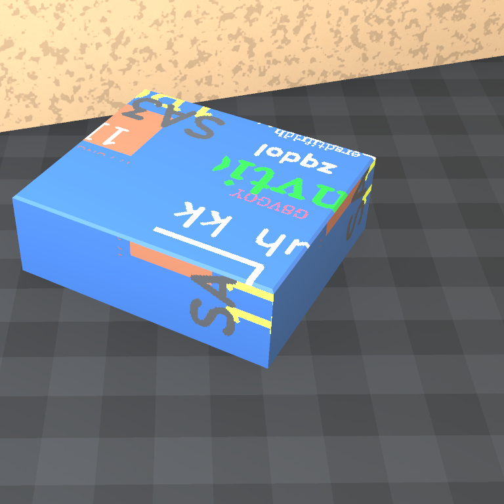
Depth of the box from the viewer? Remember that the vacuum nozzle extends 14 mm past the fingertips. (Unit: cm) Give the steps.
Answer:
Actual size: about 8.9 cm
Edges: (61, 158), (336, 269)
Size in pixels = sqrt((336 - 61)^2 + (269 - 158)^2) = 297 px
Focal length: about 930 px
Depth = focal length * actual size / size in pixels = 930 * 8.9 / 297 = 27.9 cm
